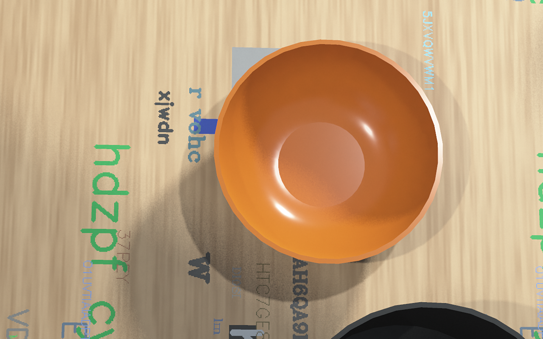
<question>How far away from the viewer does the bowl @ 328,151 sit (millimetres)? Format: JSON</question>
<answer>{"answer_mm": 799}</answer>
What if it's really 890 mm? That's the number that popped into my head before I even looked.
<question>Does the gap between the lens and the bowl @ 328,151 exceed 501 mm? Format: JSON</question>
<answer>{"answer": true}</answer>
